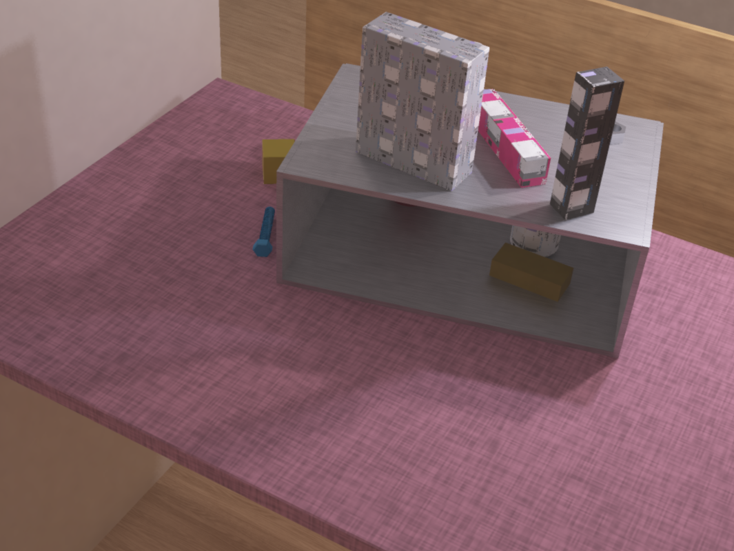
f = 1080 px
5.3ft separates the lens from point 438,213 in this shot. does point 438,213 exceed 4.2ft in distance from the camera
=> Yes.
